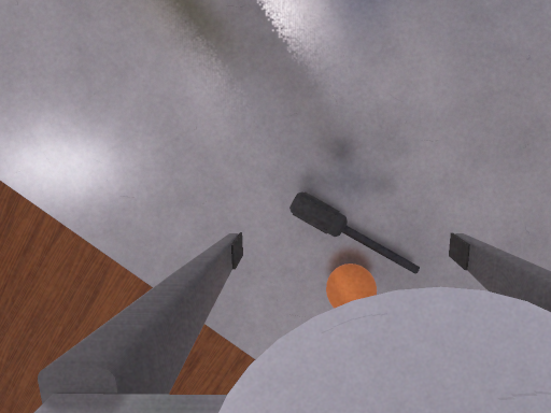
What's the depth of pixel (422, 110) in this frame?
Pixel (422, 110) sits about 25 centimeters away.
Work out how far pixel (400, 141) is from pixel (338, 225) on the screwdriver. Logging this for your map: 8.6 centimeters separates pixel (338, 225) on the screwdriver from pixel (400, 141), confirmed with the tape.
According to the information above, 8.6 centimeters.
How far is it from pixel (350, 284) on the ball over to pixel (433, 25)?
I get 21 centimeters.
